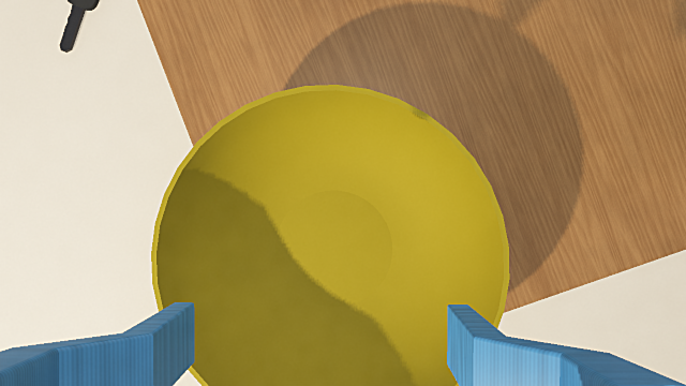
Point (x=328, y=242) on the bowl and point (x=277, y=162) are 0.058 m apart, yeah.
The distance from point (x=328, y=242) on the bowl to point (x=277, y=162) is 0.058 m.
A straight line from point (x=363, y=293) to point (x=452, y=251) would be 0.06 m long.
